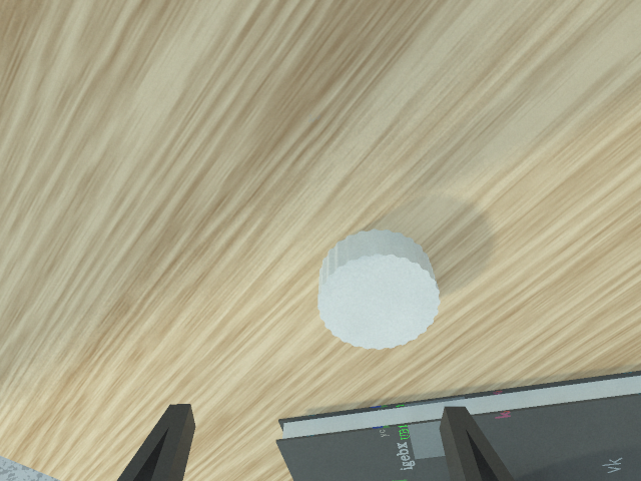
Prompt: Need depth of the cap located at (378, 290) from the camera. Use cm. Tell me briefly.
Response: Looks like 13.4 cm.

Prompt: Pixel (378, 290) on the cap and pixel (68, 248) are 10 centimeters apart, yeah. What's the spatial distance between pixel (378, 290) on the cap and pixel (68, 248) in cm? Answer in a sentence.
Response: I get 10 cm.

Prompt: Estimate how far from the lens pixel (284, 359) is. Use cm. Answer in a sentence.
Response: It's 17.3 cm away.

